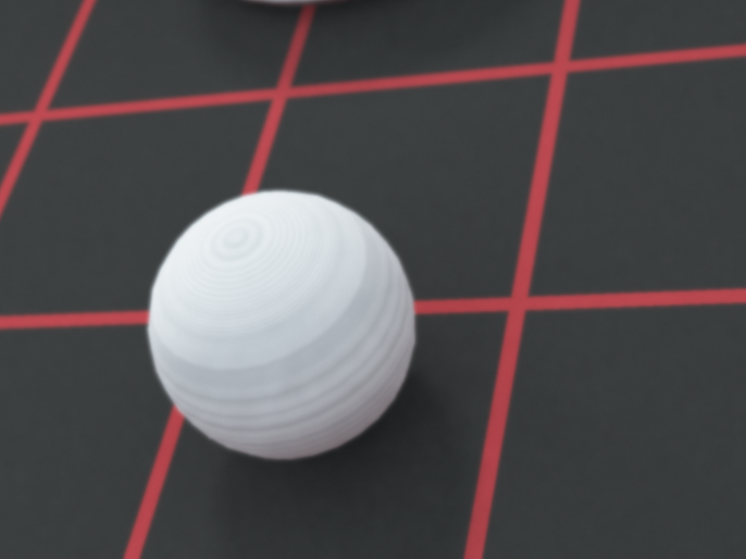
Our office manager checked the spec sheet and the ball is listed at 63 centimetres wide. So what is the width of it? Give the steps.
63 centimetres can't be right, so I'll go by the picture.
Distance ≈ 26.6 cm
Opposite edges: (149, 325), (413, 325)
Apparent span = 413 - 149 = 264 px
Focal length ≈ 1700 px
True span = distance · apparent span / focal length = 26.6 · 264 / 1700 = 4.1 cm
